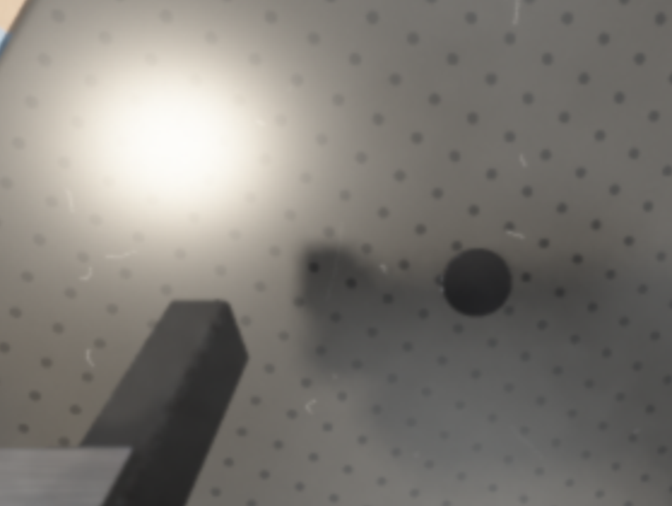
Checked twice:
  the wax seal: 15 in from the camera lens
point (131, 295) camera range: 7 in.
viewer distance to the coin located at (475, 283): 6 in.
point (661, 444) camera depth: 6 in.
